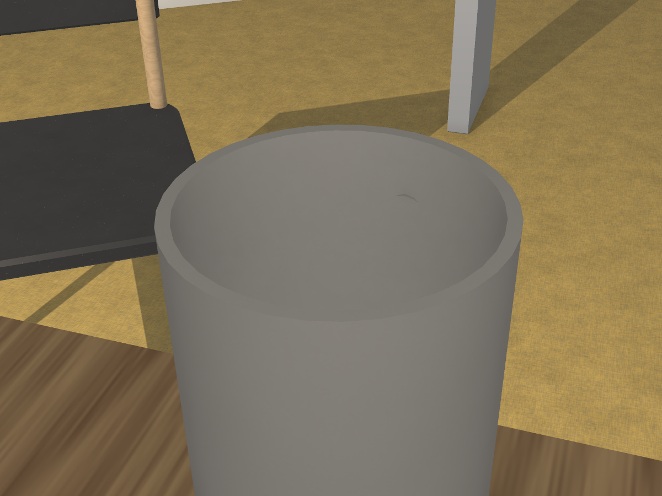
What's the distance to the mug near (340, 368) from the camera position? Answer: 154 millimeters.
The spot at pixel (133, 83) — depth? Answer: 2689 millimeters.
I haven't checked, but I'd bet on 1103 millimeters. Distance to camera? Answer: 2689 millimeters.
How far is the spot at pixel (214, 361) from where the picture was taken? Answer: 164 millimeters.
